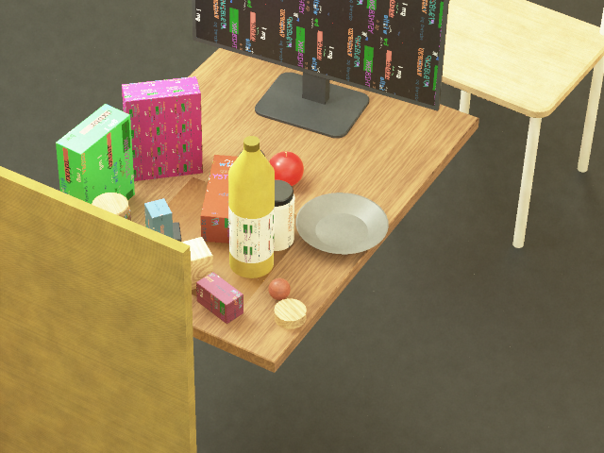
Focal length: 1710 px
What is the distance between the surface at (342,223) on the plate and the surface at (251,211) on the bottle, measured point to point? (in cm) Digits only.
30
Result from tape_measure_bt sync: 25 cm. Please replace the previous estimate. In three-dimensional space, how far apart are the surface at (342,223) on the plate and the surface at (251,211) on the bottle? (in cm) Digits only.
25
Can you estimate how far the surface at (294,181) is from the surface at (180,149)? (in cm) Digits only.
21
